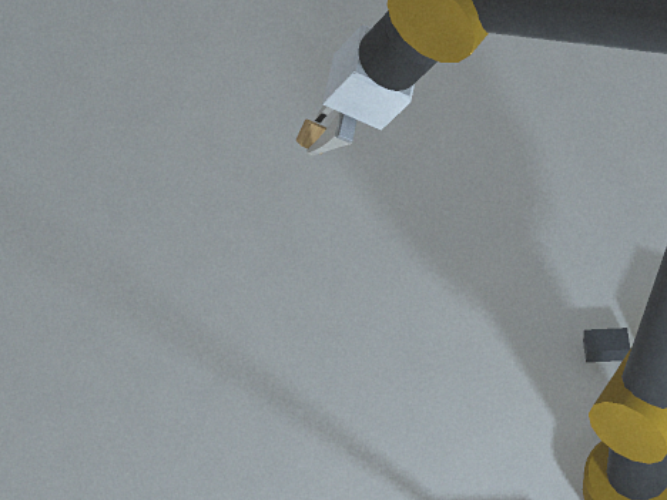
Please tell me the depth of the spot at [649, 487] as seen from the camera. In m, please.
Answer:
1.67
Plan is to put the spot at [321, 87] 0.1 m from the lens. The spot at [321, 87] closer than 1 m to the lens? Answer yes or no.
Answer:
no
